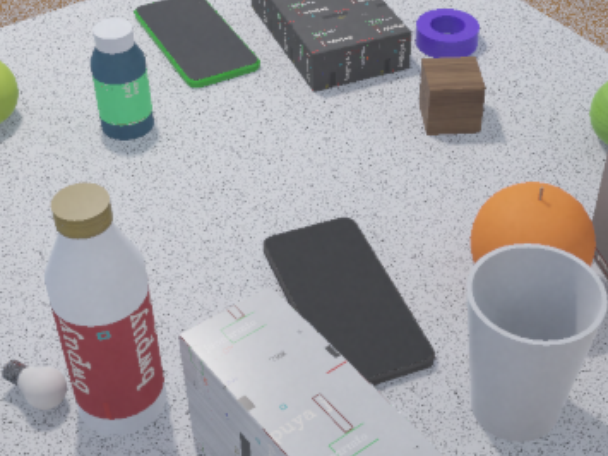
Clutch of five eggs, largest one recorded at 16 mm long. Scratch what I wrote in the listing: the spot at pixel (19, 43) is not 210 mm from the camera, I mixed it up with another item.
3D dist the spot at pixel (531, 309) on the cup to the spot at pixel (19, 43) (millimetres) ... 558
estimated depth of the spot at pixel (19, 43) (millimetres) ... 948
